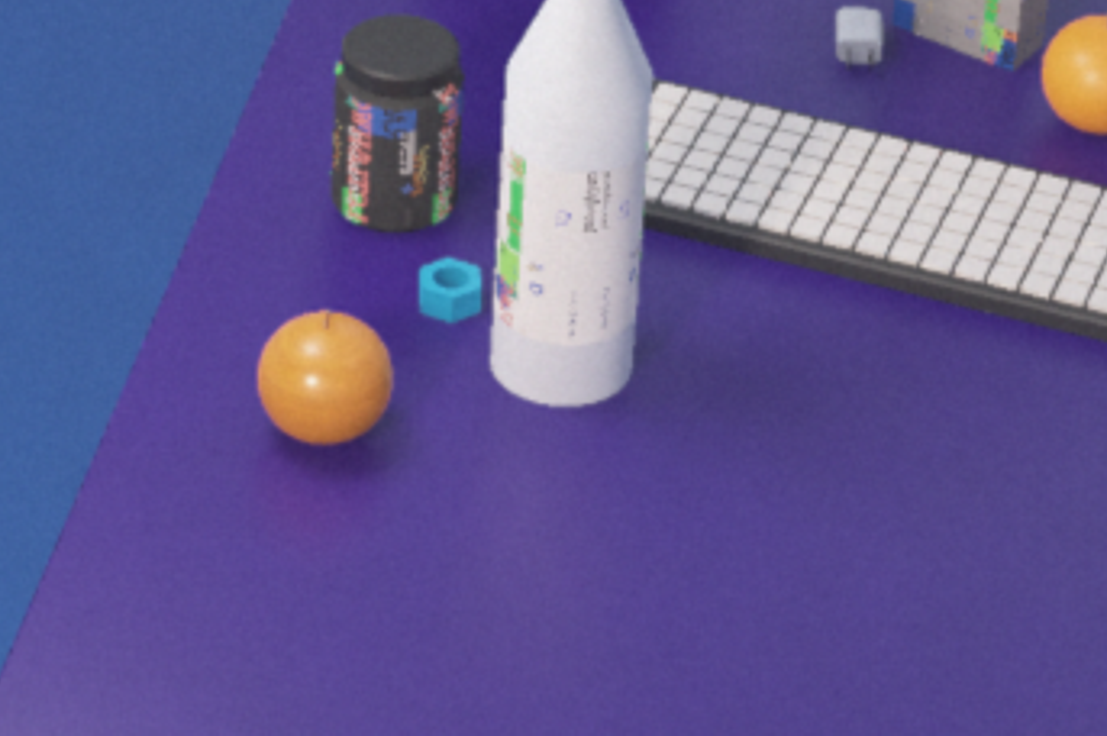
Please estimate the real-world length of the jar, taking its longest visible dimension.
0.12 m

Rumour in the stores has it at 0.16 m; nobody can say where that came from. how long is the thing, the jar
0.12 m

